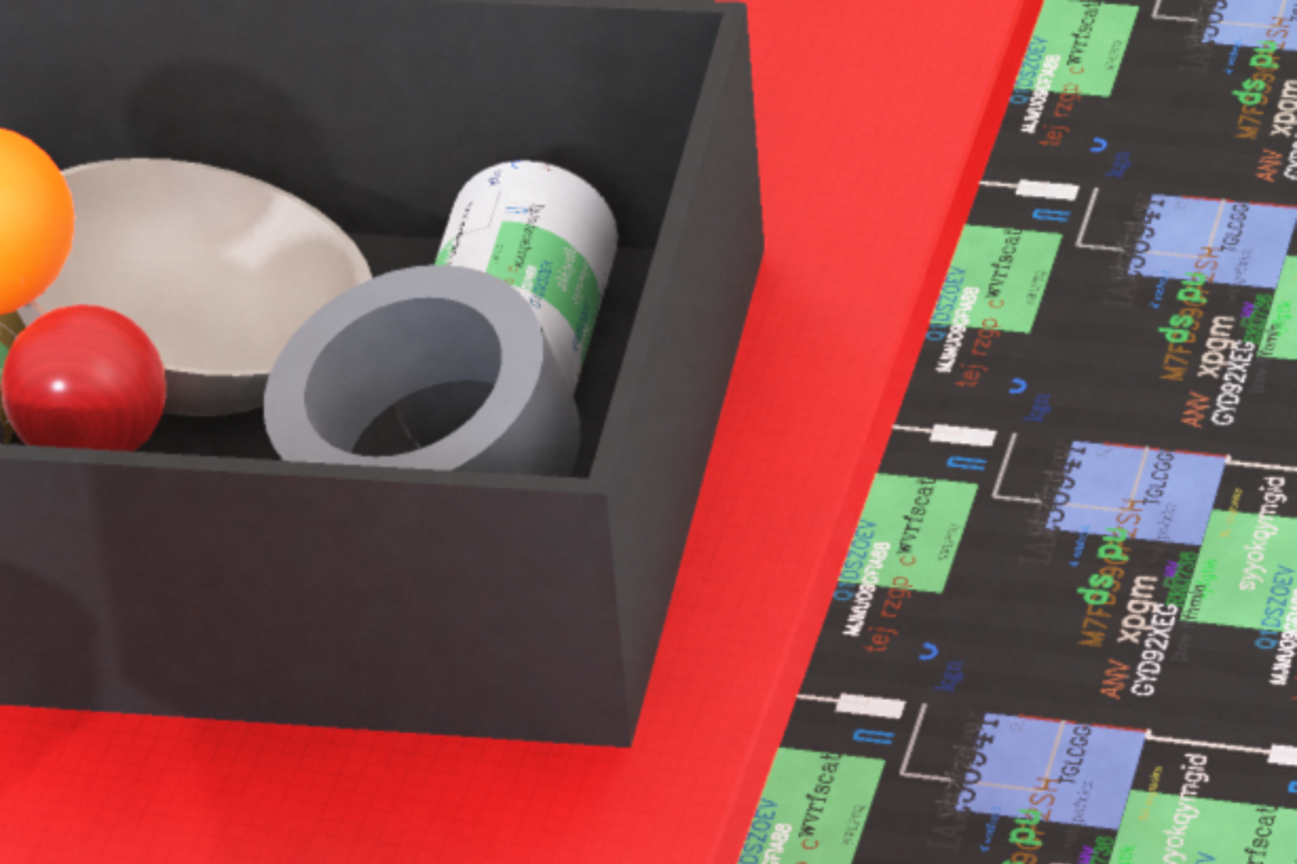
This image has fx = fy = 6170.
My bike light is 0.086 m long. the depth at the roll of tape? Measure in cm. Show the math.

Real span ≈ 11.0 cm
Opposite edges: (277, 357), (560, 374)
Span in pixels = sqrt((560 - 277)^2 + (374 - 357)^2) = 284 px
Depth = focal length * real span / span in pixels = 6170 * 11.0 / 284 = 239.0 cm
